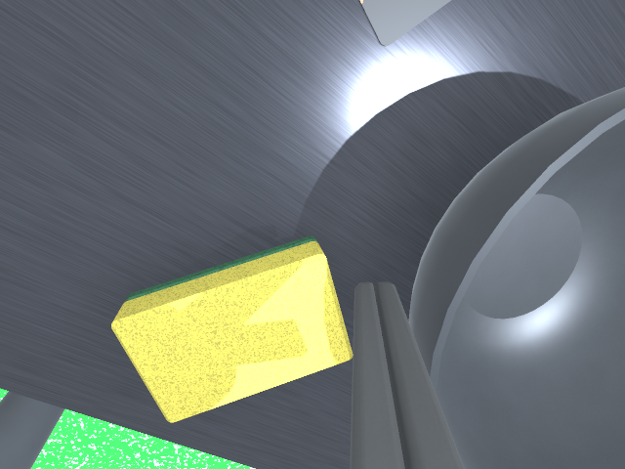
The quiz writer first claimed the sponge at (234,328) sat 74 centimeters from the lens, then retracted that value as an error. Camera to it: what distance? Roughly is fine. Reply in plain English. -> The sponge at (234,328) has a depth from the camera of 15 centimeters.
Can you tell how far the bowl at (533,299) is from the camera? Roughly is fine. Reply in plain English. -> The bowl at (533,299) is at a depth of 21 centimeters.
